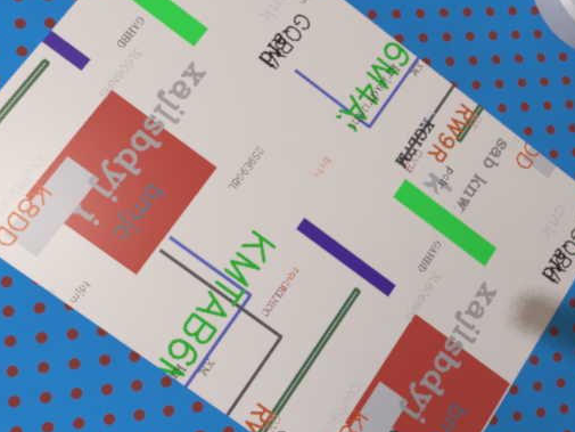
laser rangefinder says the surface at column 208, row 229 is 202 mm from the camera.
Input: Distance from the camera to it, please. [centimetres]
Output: 20.2
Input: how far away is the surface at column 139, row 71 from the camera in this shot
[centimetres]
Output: 20.3
